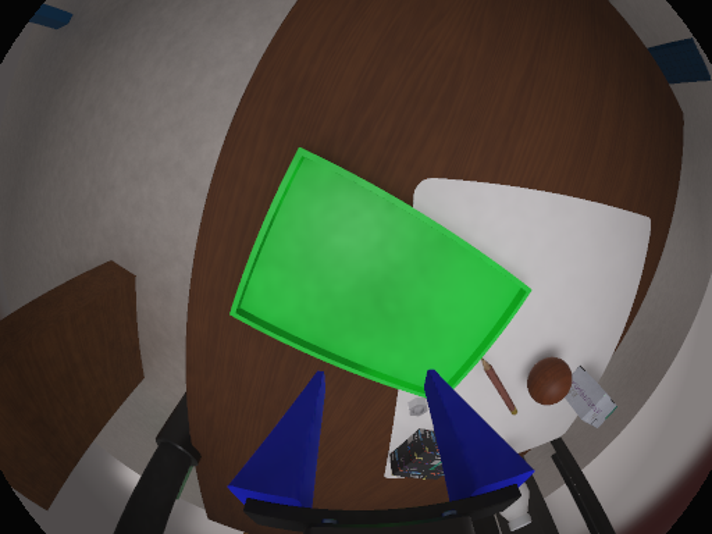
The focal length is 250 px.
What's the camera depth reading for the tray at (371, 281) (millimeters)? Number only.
194

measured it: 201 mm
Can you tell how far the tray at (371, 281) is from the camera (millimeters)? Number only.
201

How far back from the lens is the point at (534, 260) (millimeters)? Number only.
199

